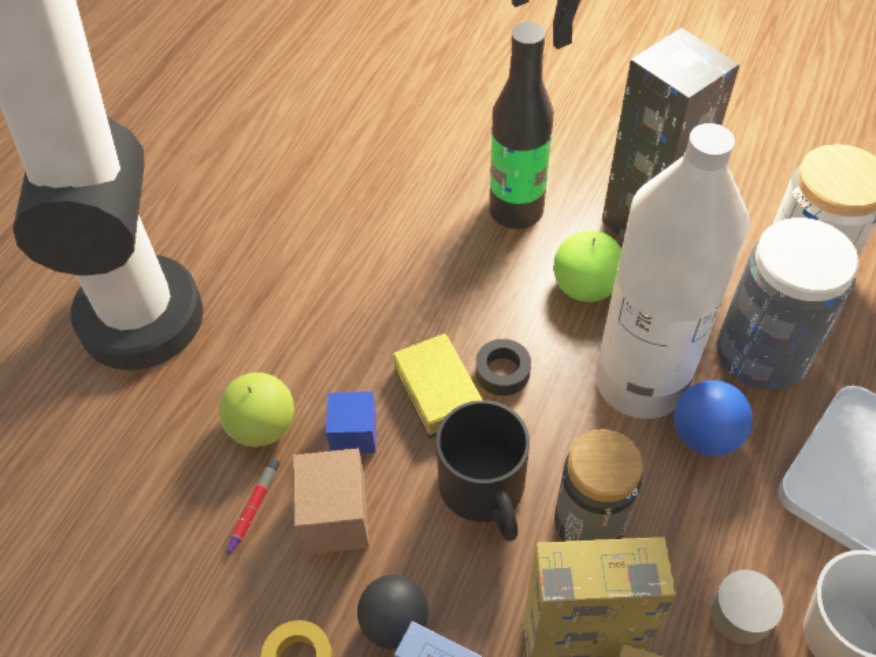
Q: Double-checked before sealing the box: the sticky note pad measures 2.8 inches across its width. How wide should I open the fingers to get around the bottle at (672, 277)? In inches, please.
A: 3.4 inches.
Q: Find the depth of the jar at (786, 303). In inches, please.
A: 30.9 inches.
